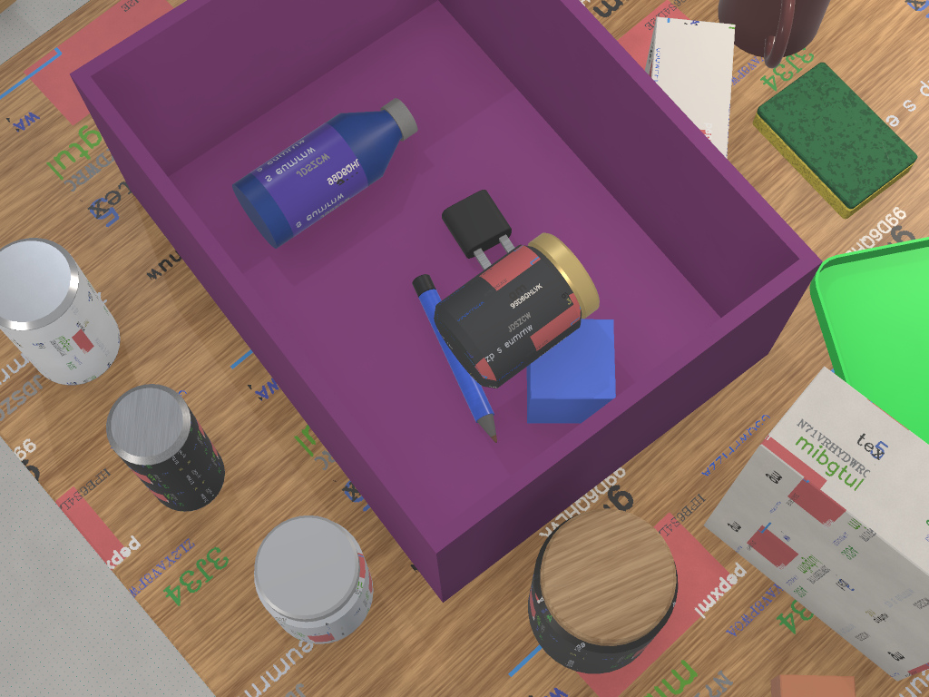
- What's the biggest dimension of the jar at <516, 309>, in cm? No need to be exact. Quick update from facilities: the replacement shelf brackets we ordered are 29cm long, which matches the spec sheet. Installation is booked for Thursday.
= 10
